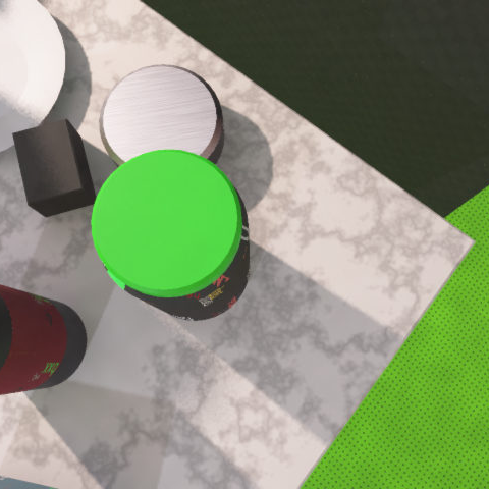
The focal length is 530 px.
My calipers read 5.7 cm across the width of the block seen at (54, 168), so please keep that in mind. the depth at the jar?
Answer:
about 30.7 cm
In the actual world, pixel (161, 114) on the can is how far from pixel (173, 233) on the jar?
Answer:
about 19.1 cm
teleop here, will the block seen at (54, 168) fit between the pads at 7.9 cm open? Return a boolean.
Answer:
true
